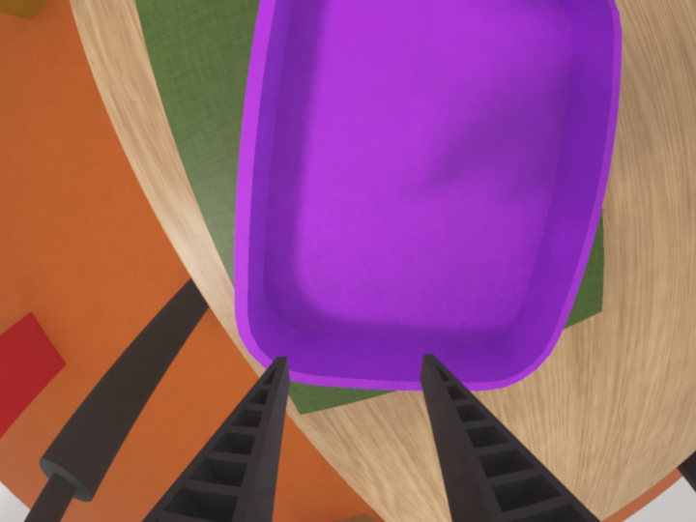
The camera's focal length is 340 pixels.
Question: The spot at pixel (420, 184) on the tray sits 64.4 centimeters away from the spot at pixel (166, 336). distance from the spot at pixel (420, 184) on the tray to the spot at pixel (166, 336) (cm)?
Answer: It's 64.4 centimeters, as stated.

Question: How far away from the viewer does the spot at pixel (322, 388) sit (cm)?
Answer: 24.6 centimeters from the camera.

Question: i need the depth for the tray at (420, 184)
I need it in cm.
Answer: The camera is 19.3 centimeters from the tray at (420, 184).

